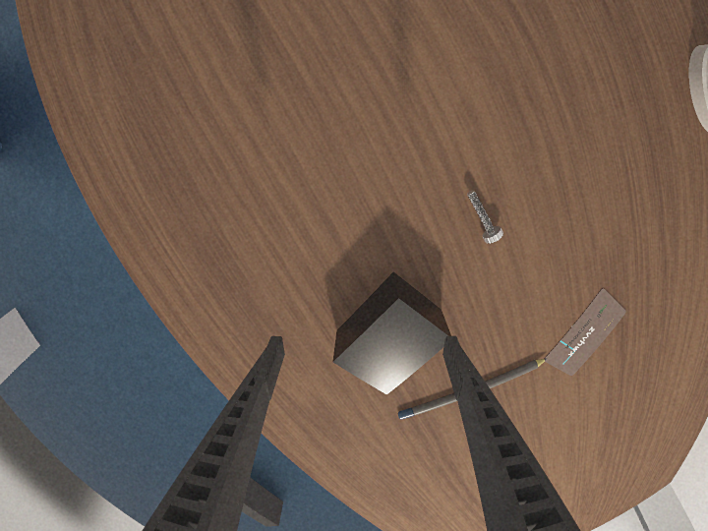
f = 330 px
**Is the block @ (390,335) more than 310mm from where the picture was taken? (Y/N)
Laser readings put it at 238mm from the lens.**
N

